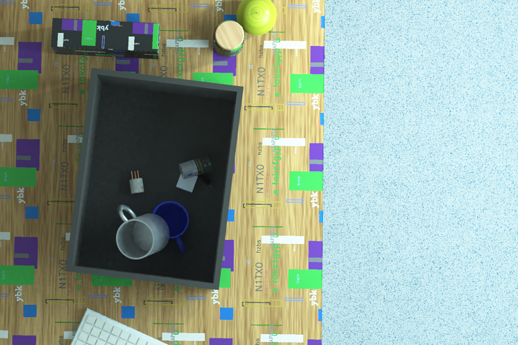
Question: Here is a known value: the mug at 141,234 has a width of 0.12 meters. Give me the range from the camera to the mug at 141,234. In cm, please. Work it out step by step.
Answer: Real size = 12.0 cm, as given
Endpoints: (117, 231), (169, 233)
Size in the image = √((169 - 117)² + (233 - 231)²) = 52 px
Focal length ≈ 1960 px
Depth = focal length × real size / size in the image = 1960 × 12.0 / 52 = 452.3 cm
